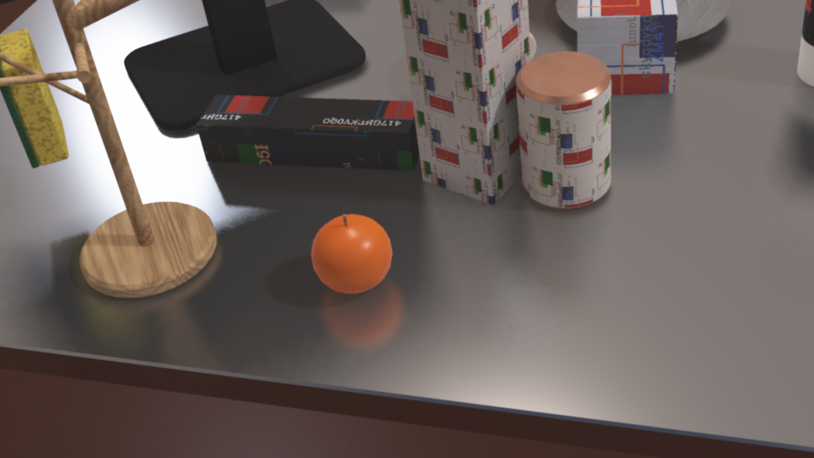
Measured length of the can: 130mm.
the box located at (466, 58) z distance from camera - 831mm.
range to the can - 844mm.
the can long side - 130mm.
